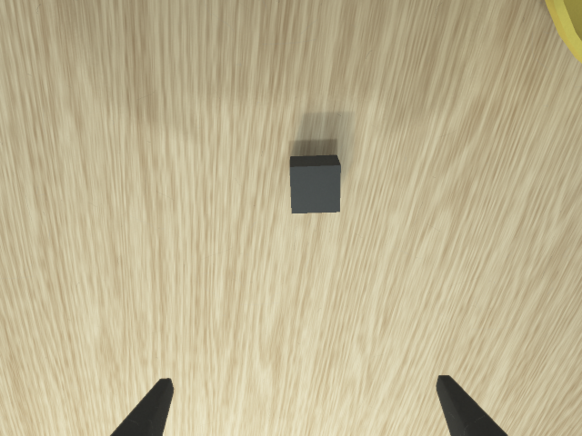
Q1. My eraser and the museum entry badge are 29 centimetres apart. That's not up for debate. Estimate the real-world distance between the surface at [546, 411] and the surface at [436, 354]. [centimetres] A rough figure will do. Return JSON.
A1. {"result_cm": 11}

